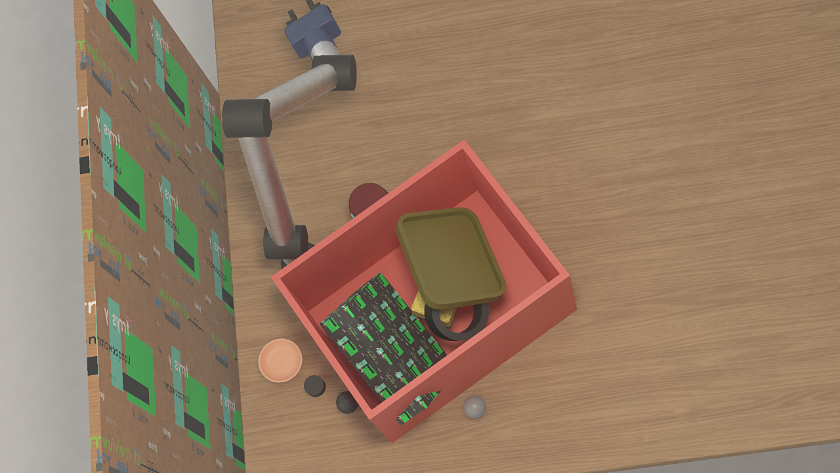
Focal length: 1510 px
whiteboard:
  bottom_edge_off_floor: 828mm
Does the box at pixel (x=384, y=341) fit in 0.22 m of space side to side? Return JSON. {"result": true}
